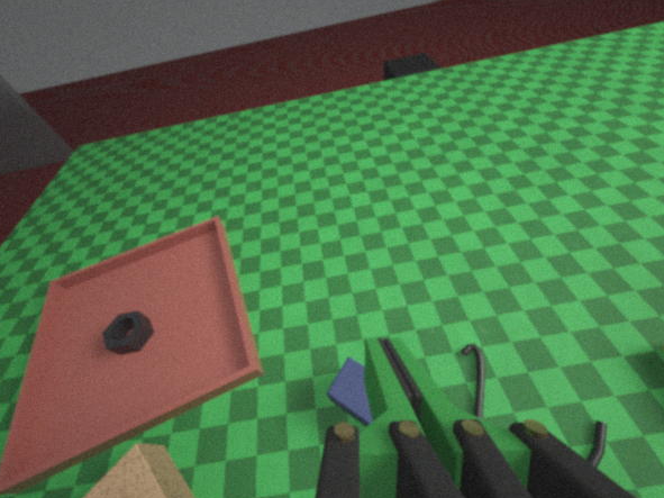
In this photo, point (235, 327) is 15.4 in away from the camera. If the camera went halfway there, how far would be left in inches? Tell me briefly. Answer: It works out to 7.7 in.
